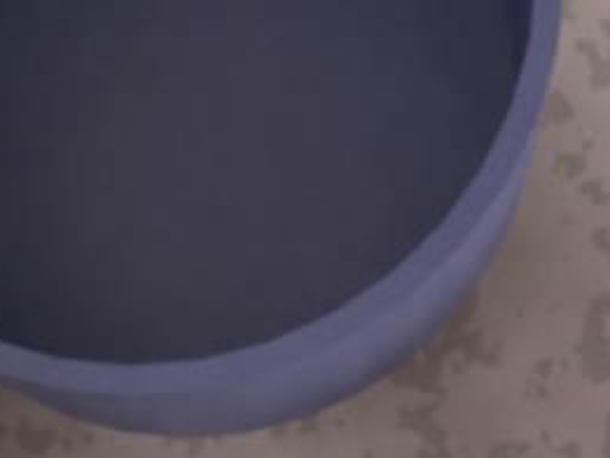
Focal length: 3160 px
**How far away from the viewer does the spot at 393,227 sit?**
approx. 397 mm

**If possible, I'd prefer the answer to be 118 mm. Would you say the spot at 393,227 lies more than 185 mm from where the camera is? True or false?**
true

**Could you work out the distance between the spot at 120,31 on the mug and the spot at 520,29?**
approx. 57 mm

